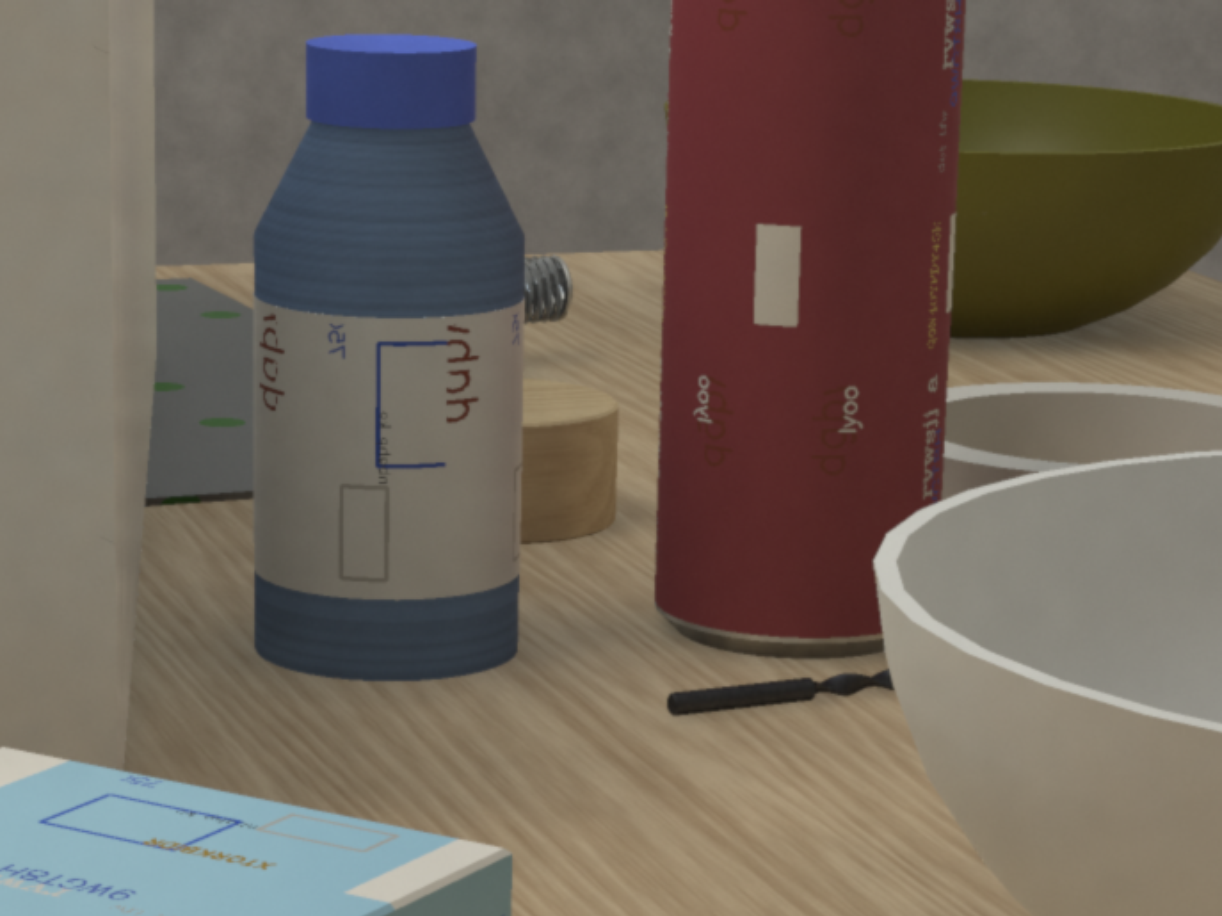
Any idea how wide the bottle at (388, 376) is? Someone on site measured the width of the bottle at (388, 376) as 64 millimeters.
64 millimeters
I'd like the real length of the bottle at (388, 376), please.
about 153 millimeters
